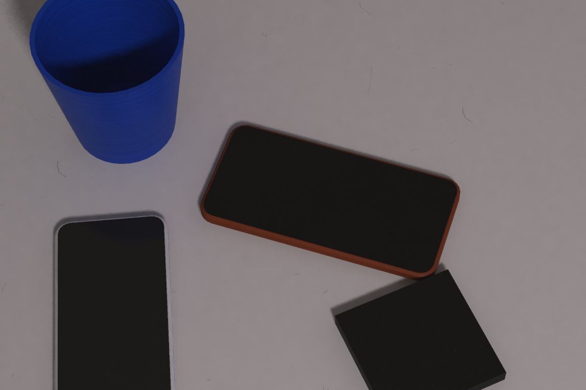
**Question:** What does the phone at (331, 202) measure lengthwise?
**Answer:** 0.15 m end to end.

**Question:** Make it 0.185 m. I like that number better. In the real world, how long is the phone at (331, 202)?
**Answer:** Probably 0.15 m.

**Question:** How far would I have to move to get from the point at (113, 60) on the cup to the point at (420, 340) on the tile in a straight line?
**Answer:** Around 0.27 m, point to point.

